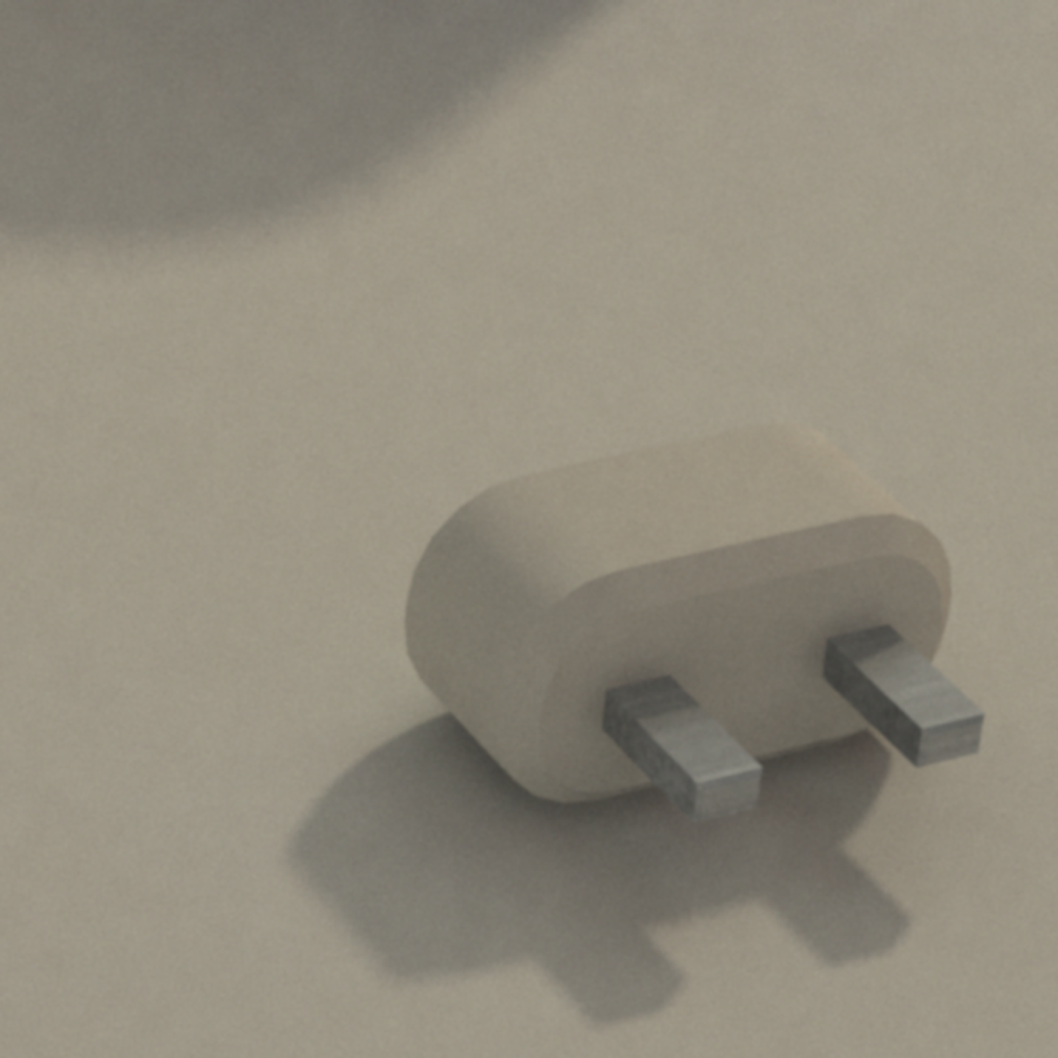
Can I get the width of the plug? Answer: roughly 4.7 cm
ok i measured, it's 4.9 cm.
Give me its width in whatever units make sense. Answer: 4.9 cm
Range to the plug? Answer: It's 49.9 cm away.
